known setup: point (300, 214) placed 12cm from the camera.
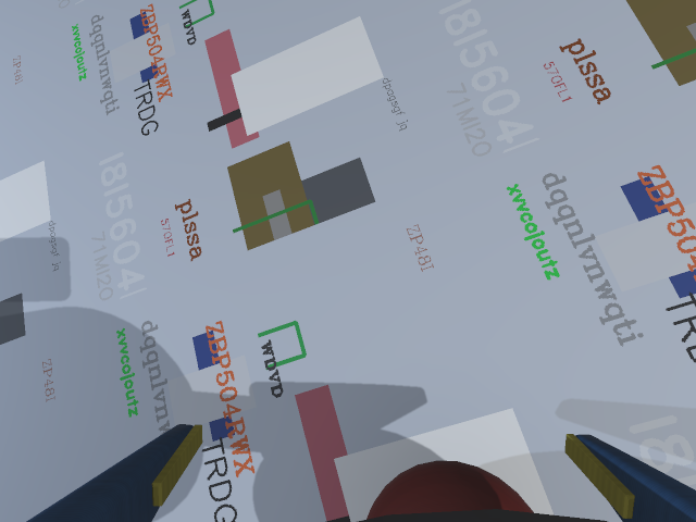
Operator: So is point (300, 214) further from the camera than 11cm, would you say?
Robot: yes
